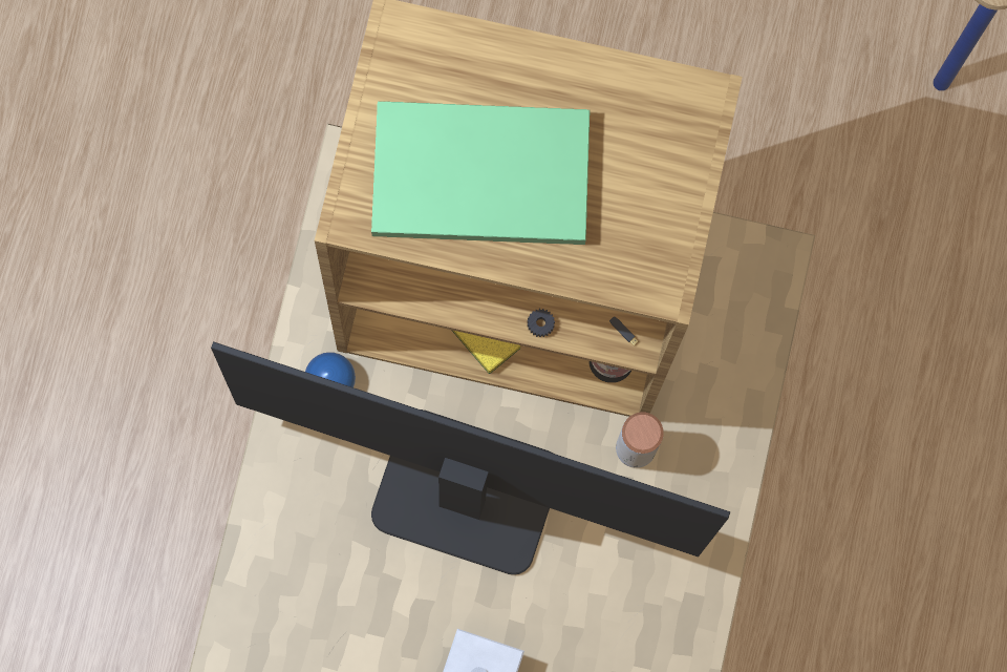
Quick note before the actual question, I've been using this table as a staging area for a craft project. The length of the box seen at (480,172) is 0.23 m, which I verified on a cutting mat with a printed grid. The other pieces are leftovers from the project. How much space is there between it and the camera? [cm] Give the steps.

Real size ≈ 23.0 cm (from the question)
Opposite edges: (375, 168), (586, 177)
Size in the image = √((586 − 375)² + (177 − 168)²) = 211 px
Focal length ≈ 2750 px
Distance = focal length × real size ÷ size in the image = 2750 × 23.0 ÷ 211 = 299.8 cm
